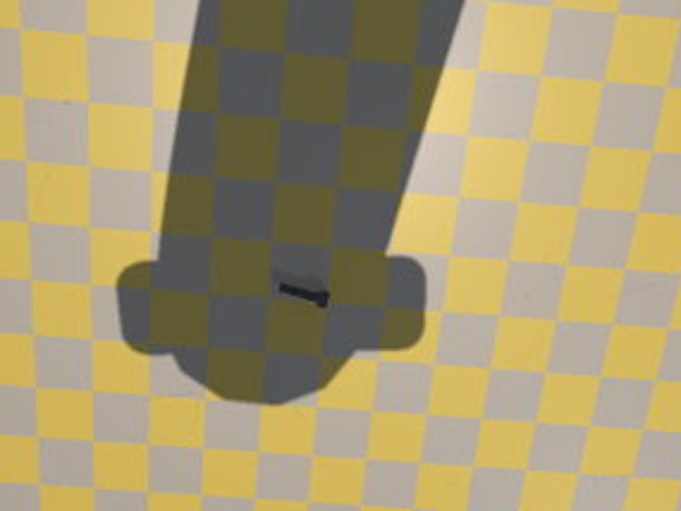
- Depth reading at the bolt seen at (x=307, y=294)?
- about 0.368 m
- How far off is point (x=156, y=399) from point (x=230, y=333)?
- about 0.059 m
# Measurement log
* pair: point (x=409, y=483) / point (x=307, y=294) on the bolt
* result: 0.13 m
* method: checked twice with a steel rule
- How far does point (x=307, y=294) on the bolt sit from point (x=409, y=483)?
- 0.13 m
